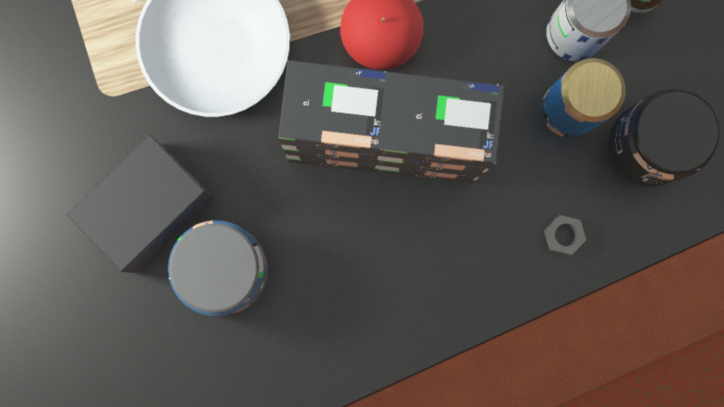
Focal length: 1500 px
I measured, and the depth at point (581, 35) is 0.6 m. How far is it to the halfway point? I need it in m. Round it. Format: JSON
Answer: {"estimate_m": 0.3}
